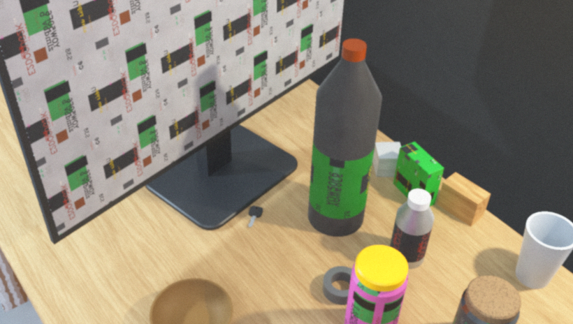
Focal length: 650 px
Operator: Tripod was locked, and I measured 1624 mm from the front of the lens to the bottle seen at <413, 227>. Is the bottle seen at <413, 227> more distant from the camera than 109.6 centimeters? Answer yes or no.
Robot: Yes
